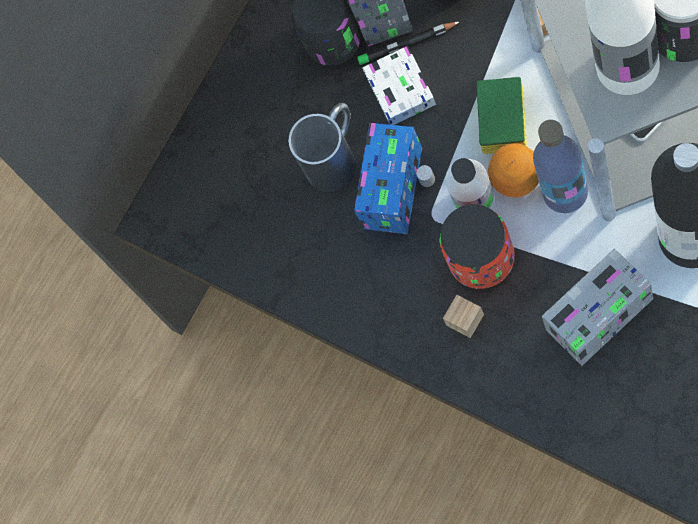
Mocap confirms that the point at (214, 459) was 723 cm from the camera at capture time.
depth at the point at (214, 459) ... 723 cm
